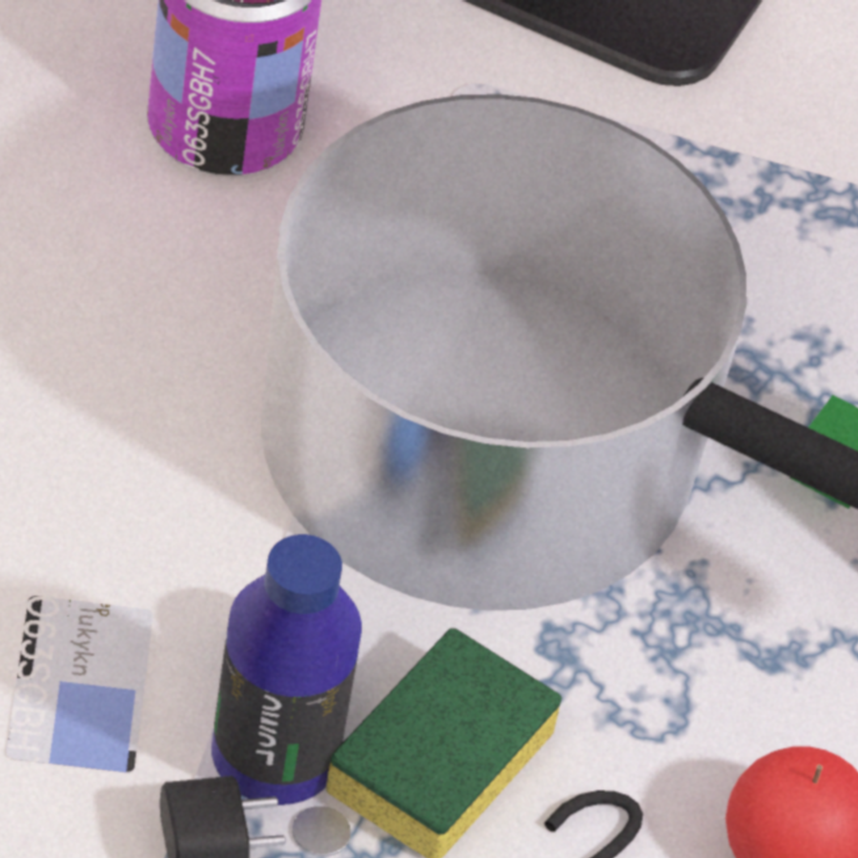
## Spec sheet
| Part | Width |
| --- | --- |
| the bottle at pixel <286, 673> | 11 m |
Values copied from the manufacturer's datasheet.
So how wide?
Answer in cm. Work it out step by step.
11 m can't be right, so I'll go by the picture.
Depth ≈ 174.0 cm
Endpoints: (223, 657), (353, 679)
Size in pixels = sqrt((353 - 223)^2 + (679 - 657)^2) = 132 px
Focal length ≈ 4330 px
True size = depth * size in pixels / focal length = 174.0 * 132 / 4330 = 5.3 cm
